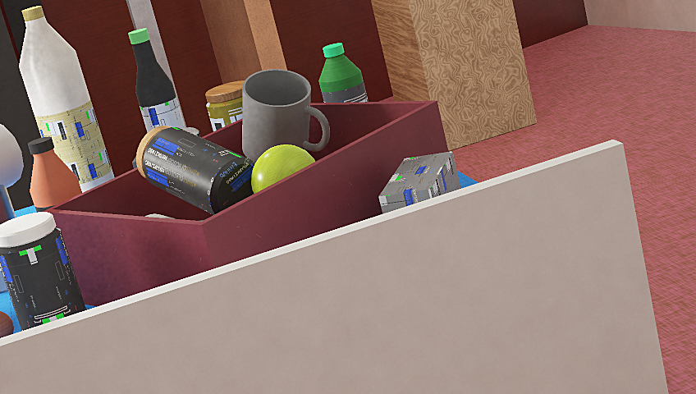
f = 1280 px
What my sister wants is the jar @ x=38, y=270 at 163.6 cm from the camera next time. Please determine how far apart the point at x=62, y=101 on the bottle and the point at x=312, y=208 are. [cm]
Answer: 64.1 cm
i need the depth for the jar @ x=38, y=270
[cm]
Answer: 136.8 cm
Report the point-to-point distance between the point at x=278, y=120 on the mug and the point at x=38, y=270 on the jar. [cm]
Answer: 39.6 cm
